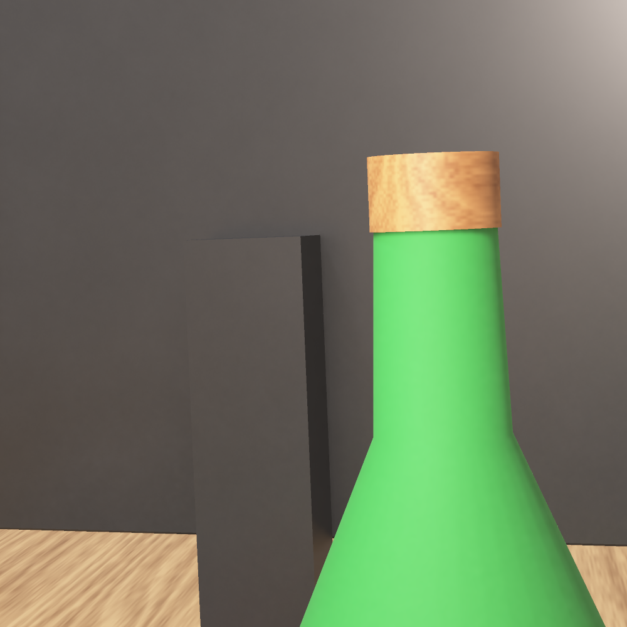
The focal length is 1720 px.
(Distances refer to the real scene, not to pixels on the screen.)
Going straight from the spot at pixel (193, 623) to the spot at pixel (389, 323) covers 0.887 m.
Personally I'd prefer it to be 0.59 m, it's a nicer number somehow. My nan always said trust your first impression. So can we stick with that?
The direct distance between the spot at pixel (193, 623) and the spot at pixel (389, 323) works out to 0.887 m.
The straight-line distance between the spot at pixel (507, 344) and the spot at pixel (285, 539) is 0.128 m.
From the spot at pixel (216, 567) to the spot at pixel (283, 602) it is 0.034 m.
